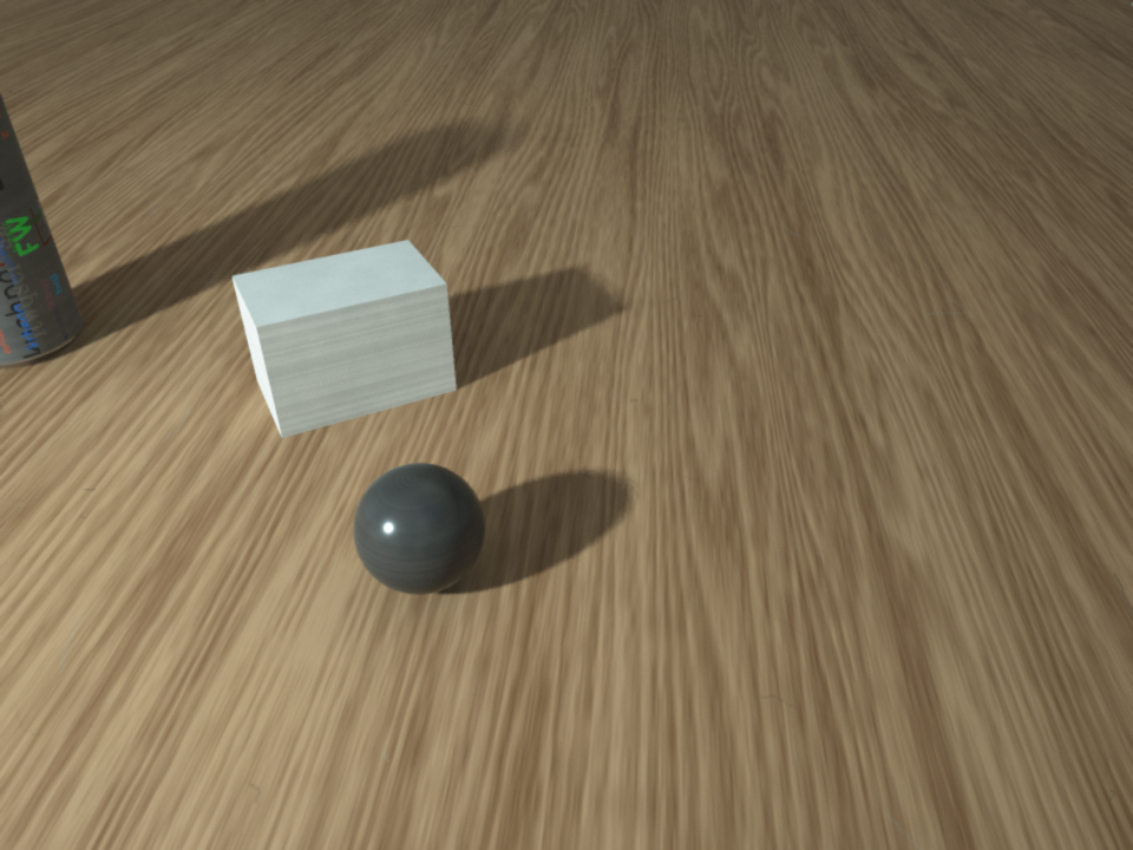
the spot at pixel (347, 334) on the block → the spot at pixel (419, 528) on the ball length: 0.109m
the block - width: 0.075m
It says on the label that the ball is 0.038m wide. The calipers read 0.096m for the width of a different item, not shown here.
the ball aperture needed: 0.038m
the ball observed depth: 0.254m
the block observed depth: 0.333m
